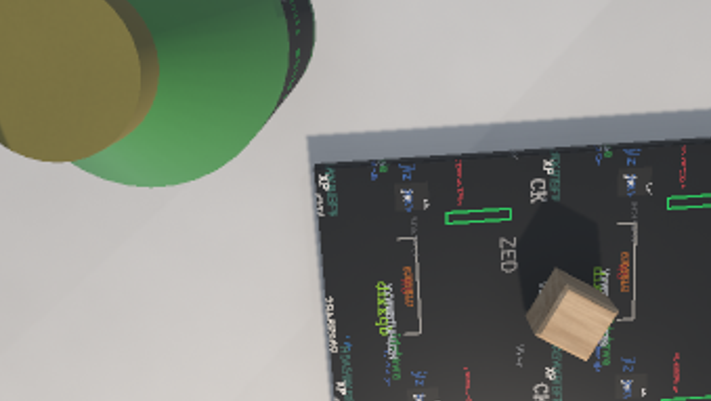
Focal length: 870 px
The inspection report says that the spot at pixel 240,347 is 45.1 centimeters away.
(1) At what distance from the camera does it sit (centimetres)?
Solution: 45.1 centimeters
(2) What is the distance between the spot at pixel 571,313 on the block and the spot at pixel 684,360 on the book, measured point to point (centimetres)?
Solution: 8.2 centimeters
